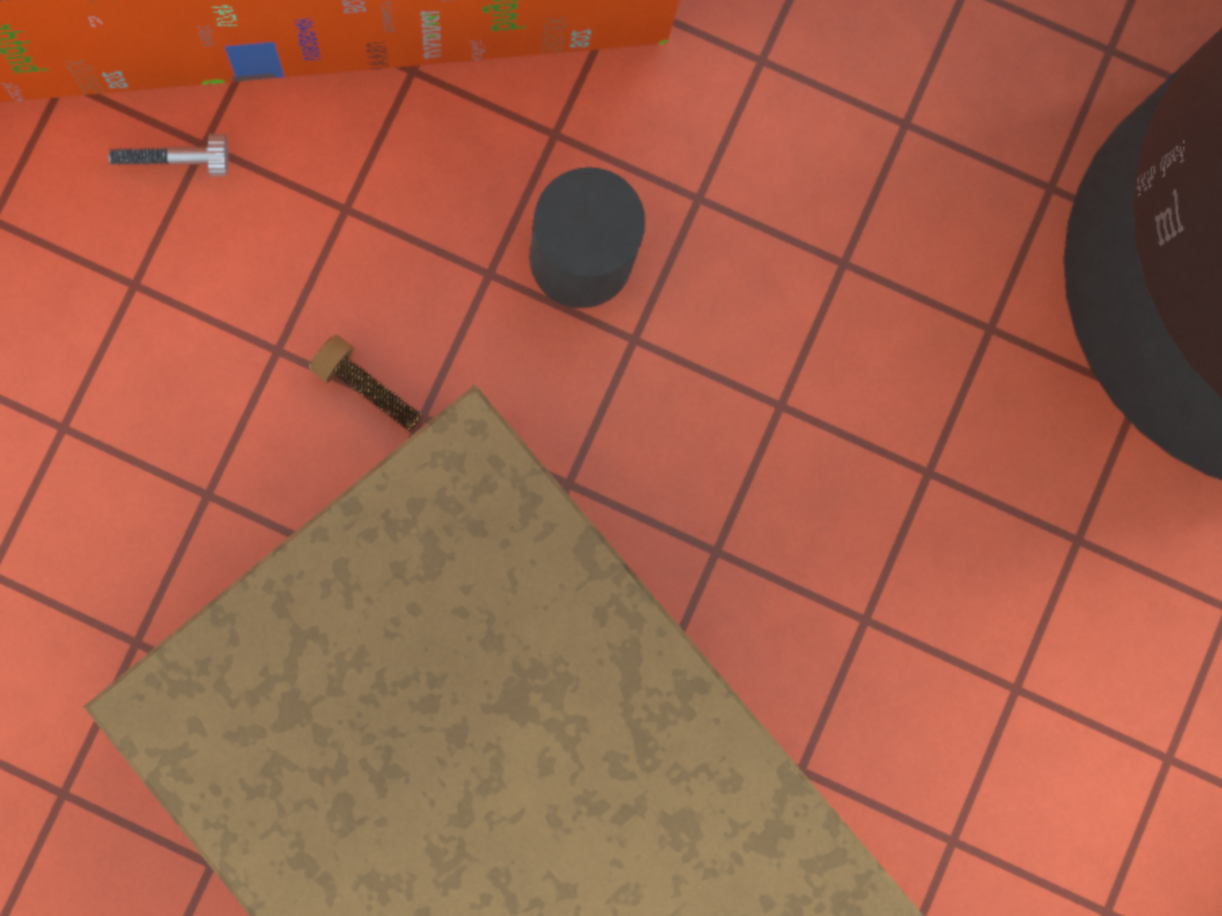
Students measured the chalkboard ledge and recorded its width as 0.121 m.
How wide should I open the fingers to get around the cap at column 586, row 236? 0.017 m
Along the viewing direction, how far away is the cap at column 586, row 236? 0.341 m
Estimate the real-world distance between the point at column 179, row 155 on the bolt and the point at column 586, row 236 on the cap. 0.074 m
